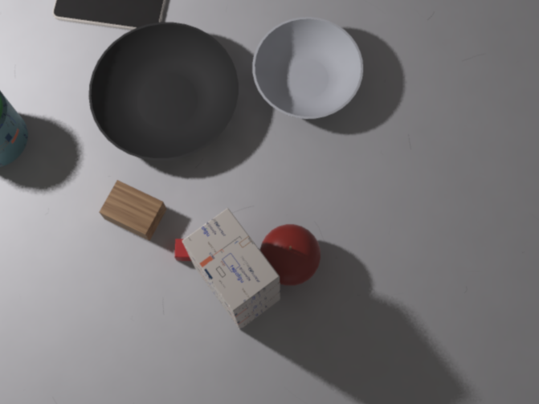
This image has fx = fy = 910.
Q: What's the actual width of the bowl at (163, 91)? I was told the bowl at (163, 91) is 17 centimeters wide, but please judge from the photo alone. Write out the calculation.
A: Distance ≈ 117.2 cm
Edge pixels: (92, 115), (235, 67)
Apparent span = √((235 - 92)² + (115 - 67)²) = 151 px
Physical span = distance · apparent span / focal length = 117.2 · 151 / 910 = 19.4 cm
